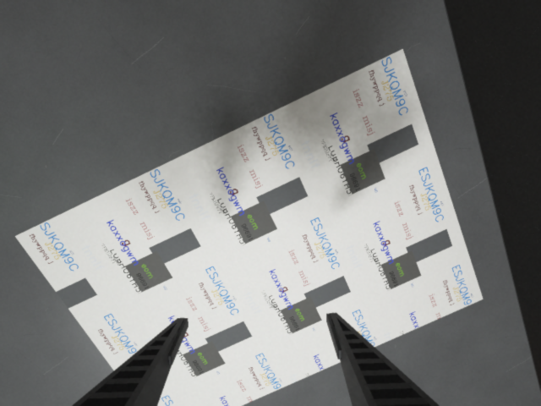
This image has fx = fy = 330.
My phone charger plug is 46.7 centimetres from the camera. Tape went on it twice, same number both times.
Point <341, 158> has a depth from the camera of 23.9 centimetres.
